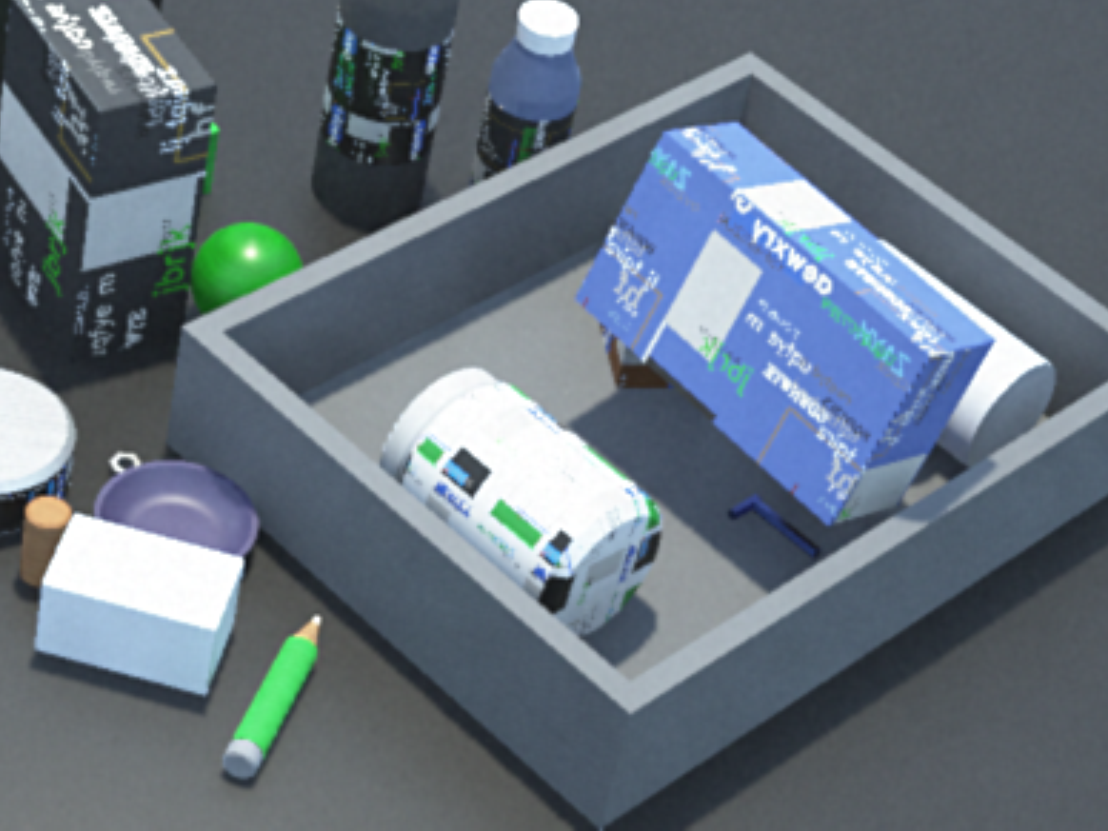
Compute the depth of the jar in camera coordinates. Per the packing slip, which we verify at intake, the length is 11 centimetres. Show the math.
Physical span = 11.0 cm (from the question)
Edge pixels: (418, 400), (637, 587)
Span in the image = √((637 - 418)² + (587 - 400)²) = 288 px
Focal length ≈ 3600 px
Distance = focal length × physical span / span in the image = 3600 × 11.0 / 288 = 137.5 cm
